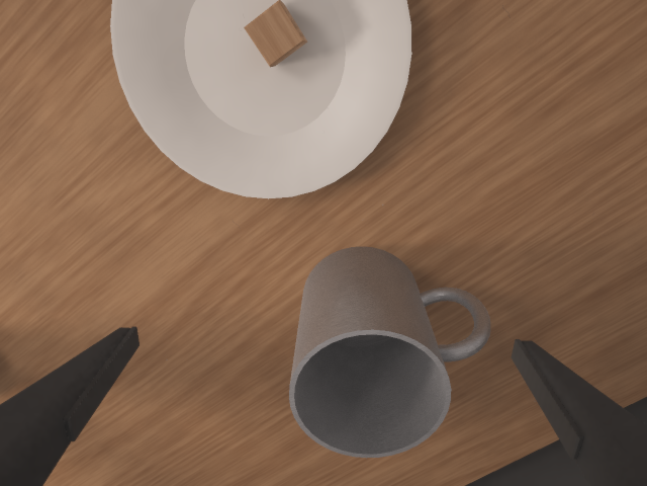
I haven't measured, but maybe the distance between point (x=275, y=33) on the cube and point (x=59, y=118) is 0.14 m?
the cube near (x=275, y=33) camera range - 0.26 m
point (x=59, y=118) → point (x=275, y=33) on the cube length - 0.17 m
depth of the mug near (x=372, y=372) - 0.34 m
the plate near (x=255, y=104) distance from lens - 0.3 m
